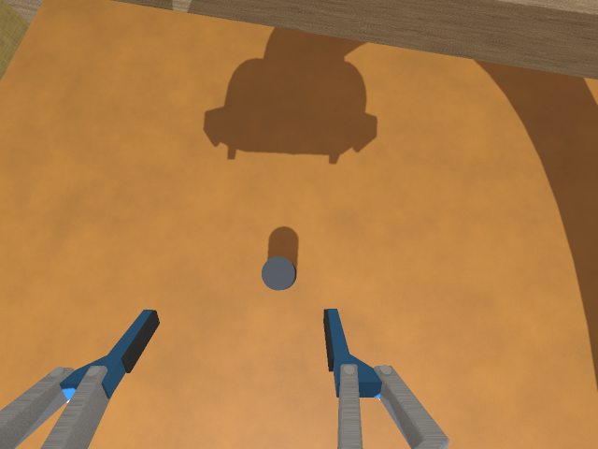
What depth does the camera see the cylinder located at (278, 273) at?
24.6 cm.
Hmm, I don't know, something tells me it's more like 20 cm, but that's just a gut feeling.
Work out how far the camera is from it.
24.6 cm.
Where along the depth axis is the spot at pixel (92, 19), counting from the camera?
35 cm.
